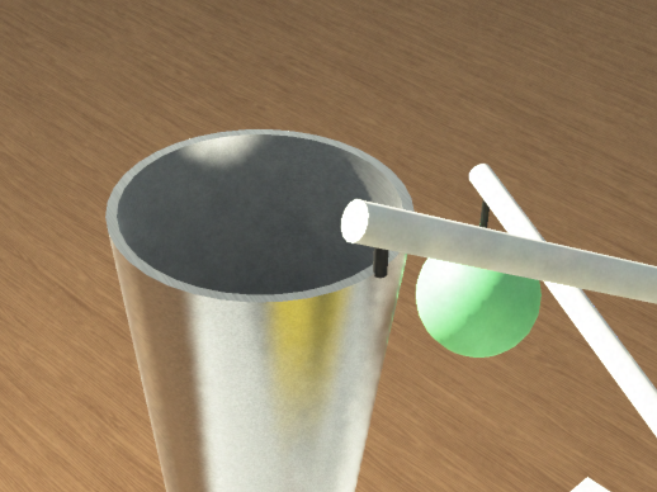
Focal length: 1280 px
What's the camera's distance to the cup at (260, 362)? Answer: The cup at (260, 362) is at a depth of 32.8 cm.
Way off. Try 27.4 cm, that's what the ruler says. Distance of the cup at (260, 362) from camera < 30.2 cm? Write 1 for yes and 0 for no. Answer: 1
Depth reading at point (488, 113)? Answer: In camera coordinates, point (488, 113) has a depth of 231.5 cm.
